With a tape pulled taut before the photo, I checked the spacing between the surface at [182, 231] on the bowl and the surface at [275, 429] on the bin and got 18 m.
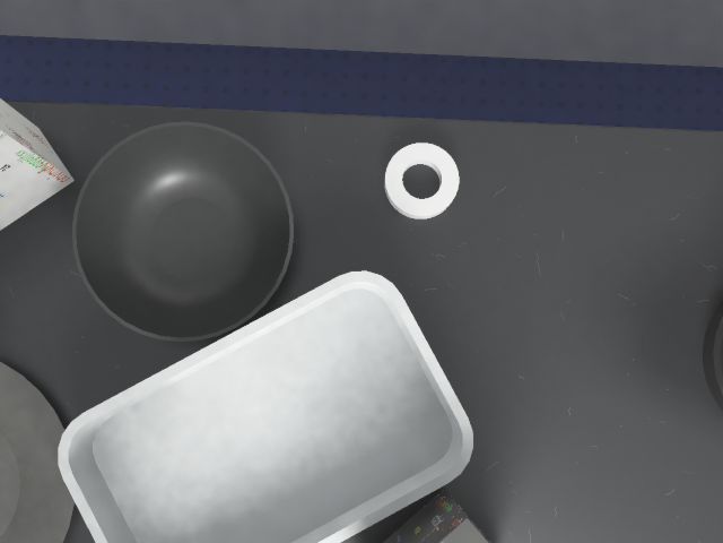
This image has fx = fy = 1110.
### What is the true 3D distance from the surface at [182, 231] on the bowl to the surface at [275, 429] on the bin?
Roughly 17.7 centimetres. The 18 m figure must have the wrong number or unit.

